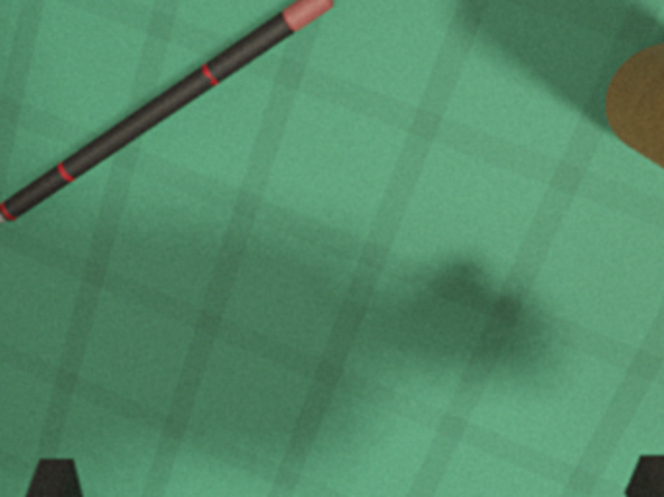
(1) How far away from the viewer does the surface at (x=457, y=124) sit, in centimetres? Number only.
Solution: 21.2
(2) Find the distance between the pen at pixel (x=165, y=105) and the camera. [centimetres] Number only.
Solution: 22
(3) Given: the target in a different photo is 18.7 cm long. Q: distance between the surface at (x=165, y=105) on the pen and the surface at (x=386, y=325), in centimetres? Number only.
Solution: 9.5
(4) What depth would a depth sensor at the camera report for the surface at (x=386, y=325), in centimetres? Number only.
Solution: 23.1
